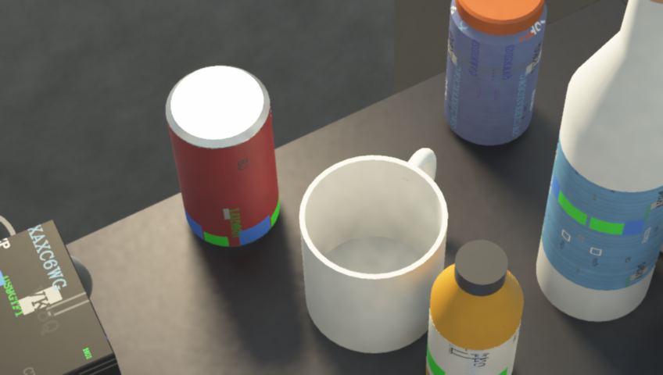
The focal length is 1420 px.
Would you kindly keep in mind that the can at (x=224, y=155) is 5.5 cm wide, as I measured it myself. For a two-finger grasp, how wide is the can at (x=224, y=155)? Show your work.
Actual size ≈ 5.5 cm, as given
Answer: 5.5 cm
